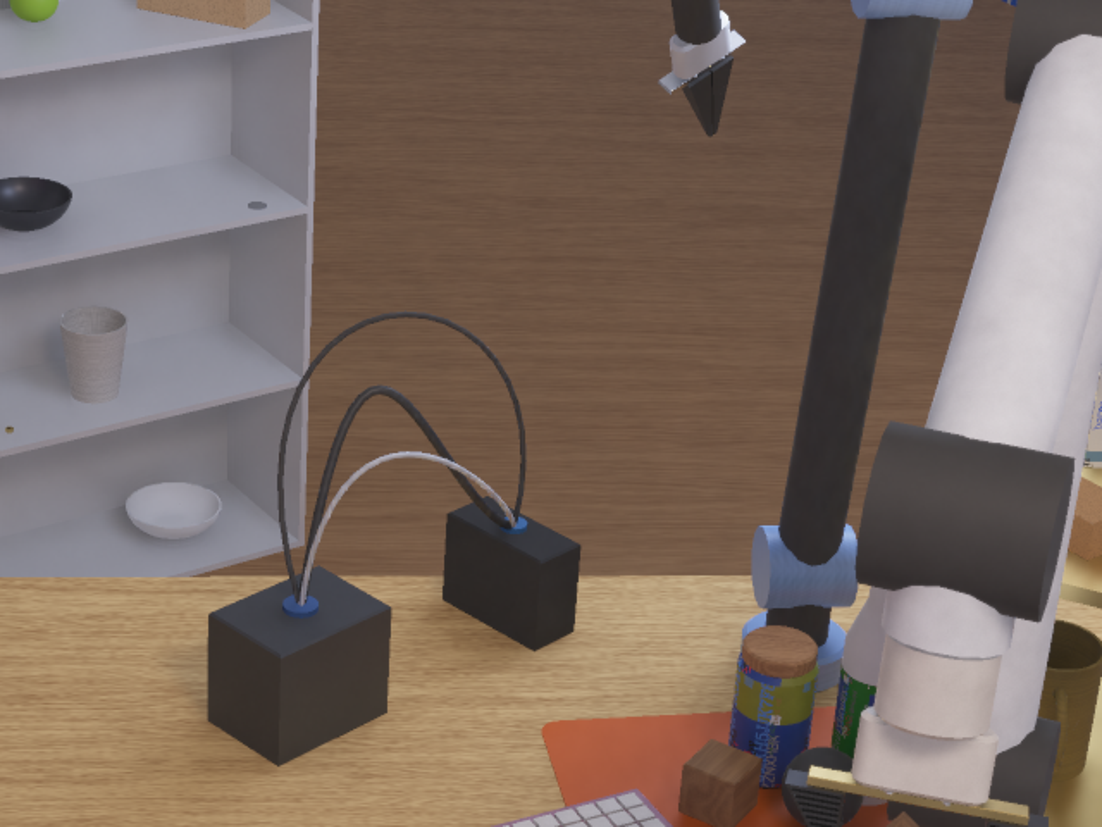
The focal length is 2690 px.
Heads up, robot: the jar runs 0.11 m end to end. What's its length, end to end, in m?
0.11 m
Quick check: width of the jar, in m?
0.05 m
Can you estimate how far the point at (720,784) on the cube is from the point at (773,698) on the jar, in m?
0.07 m
